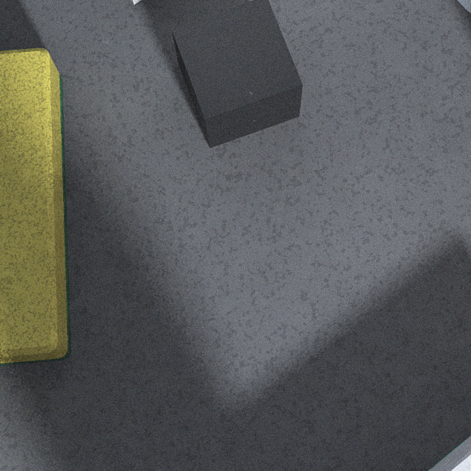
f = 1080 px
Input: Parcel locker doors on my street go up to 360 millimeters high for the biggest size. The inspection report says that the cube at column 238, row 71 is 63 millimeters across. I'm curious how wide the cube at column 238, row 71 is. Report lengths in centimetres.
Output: 6.3 cm
